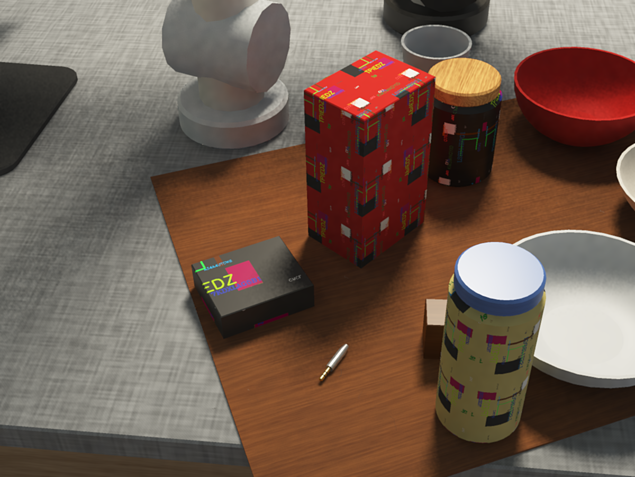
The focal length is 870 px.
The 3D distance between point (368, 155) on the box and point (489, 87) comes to 6.9 in.
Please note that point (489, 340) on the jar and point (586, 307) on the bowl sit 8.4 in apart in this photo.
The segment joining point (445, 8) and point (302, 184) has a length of 14 in.
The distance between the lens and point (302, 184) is 35.3 in.
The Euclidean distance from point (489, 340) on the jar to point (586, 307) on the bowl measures 8.4 in.
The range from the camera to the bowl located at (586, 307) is 29.6 in.
